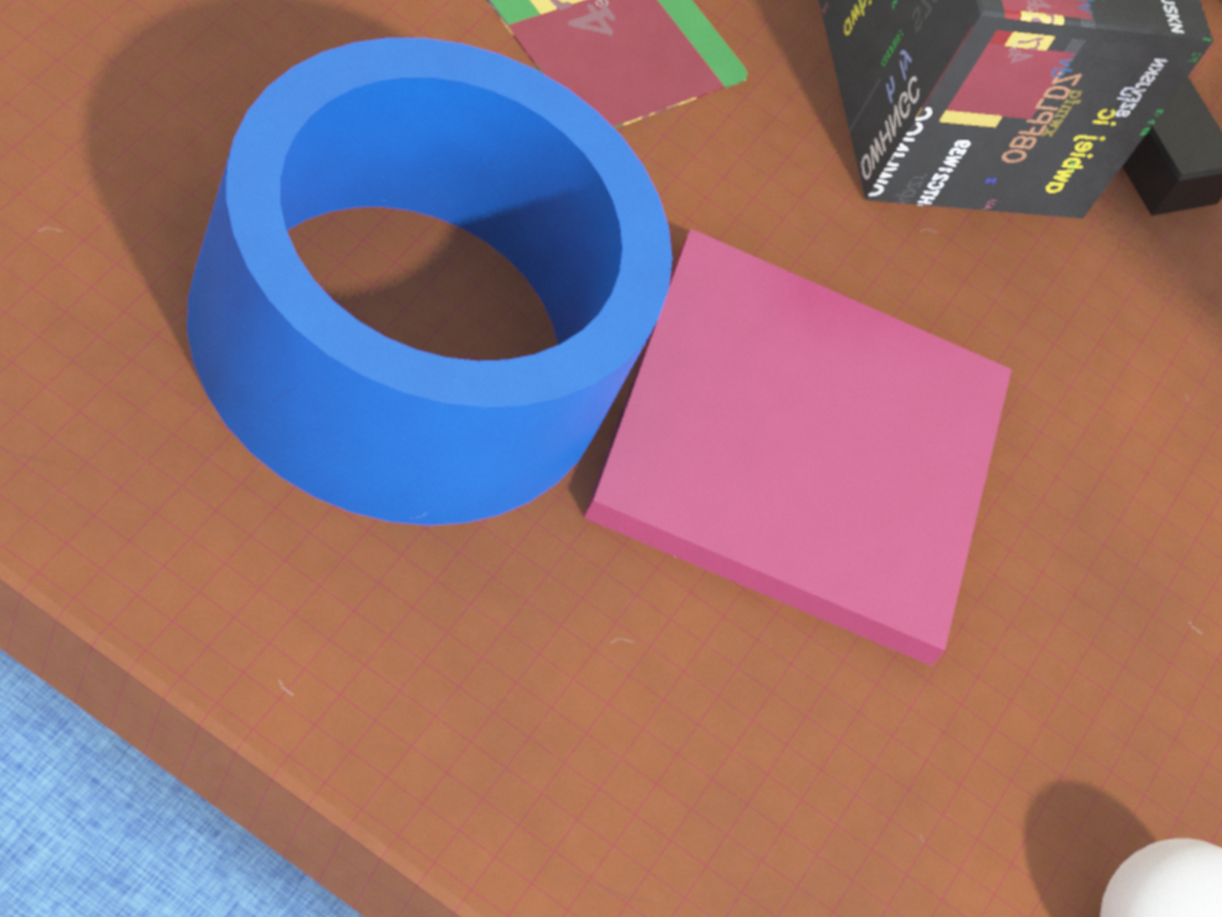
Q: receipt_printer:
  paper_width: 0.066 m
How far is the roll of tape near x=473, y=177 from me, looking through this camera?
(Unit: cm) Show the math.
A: Physical span ≈ 9.4 cm
Edges: (222, 181), (622, 381)
Span in pixels = √((622 - 222)² + (381 - 181)²) = 447 px
Focal length ≈ 2620 px
Depth = focal length × physical span / span in pixels = 2620 × 9.4 / 447 = 55.1 cm
